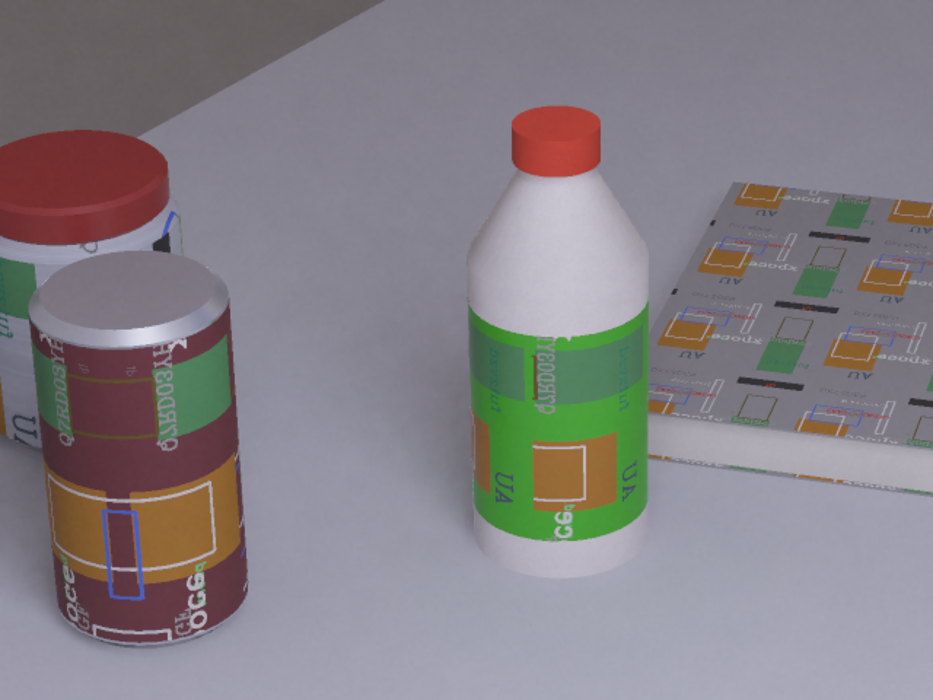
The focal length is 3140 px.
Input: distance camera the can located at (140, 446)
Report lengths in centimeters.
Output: 102.4
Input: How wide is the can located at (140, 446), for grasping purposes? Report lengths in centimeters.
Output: 6.5
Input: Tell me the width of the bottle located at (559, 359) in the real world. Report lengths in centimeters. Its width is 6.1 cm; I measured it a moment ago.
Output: 6.1
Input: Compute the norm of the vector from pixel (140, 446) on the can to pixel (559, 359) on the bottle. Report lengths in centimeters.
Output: 14.3
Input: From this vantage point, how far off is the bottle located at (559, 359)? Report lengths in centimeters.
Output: 105
